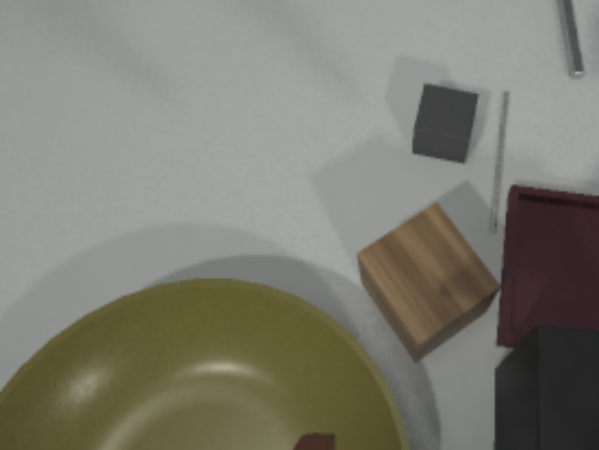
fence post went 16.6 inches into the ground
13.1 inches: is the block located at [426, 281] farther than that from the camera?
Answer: nope
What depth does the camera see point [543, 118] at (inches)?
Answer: 11.4 inches
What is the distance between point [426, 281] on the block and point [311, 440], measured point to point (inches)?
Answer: 4.2 inches
